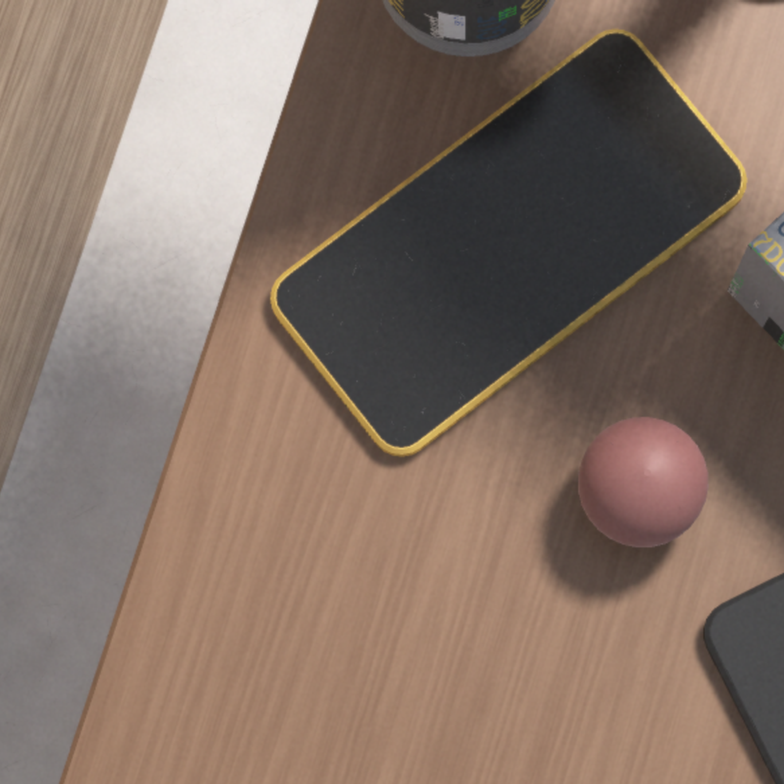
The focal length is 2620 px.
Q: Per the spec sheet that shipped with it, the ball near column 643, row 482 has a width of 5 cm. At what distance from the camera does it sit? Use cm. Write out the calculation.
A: Real size ≈ 5.0 cm (your figure)
Endpoints: (578, 482), (708, 482)
Size in pixels = 708 - 578 = 130 px
Distance = focal length * real size / size in pixels = 2620 * 5.0 / 130 = 100.8 cm
